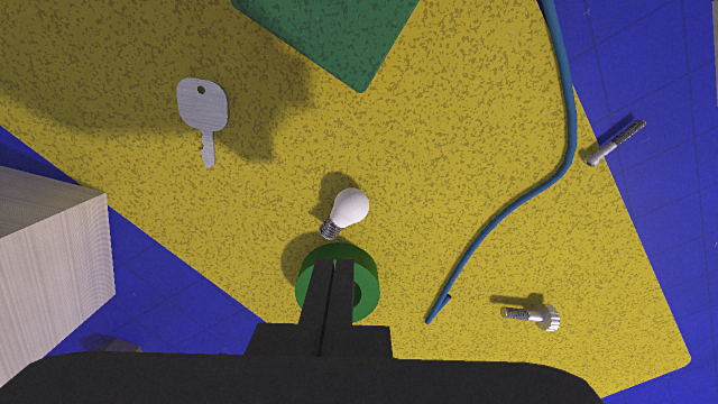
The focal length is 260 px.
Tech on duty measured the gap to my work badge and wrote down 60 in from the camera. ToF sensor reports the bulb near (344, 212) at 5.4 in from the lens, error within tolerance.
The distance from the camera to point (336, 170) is 5.8 in.
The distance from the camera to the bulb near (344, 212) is 5.4 in.
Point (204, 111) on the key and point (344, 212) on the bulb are 3.4 in apart.
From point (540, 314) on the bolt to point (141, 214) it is 10.5 in.
